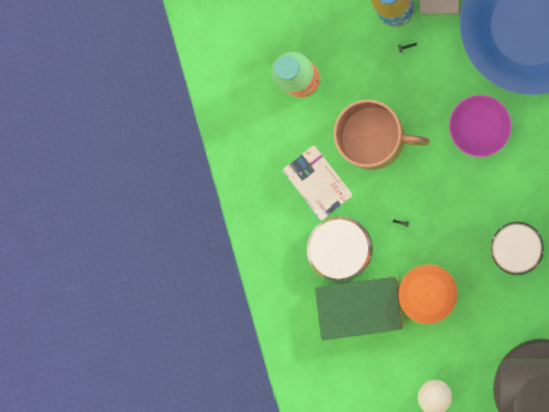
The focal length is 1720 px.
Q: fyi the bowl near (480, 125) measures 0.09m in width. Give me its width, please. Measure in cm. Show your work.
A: Physical size: about 9.0 cm, as given
There's nothing to calculate: the width is 9.0 cm.
